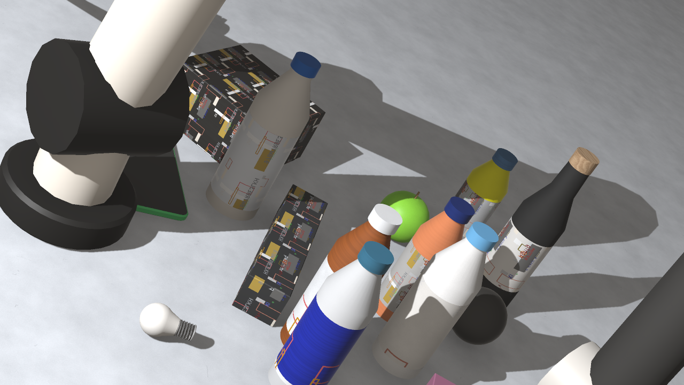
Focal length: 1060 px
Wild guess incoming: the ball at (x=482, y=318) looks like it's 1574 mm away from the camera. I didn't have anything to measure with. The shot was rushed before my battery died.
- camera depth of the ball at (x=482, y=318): 1179 mm
